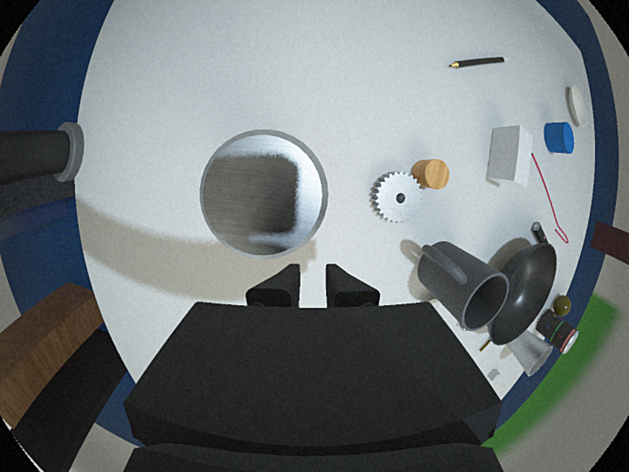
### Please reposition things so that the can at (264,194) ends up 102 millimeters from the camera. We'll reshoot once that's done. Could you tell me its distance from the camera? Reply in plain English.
In camera coordinates, the can at (264,194) has a depth of 115 millimeters.

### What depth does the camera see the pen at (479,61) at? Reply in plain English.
Measured from the camera, the pen at (479,61) is 175 millimeters away.

